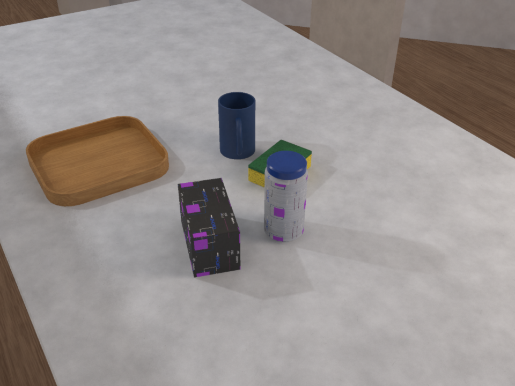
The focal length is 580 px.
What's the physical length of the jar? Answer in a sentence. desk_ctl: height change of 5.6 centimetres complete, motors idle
I make the jar about 14.3 centimetres.

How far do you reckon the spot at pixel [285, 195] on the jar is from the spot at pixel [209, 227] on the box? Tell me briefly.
Roughly 12.1 centimetres in a straight line.

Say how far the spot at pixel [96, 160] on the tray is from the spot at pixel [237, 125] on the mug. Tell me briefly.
~28 centimetres

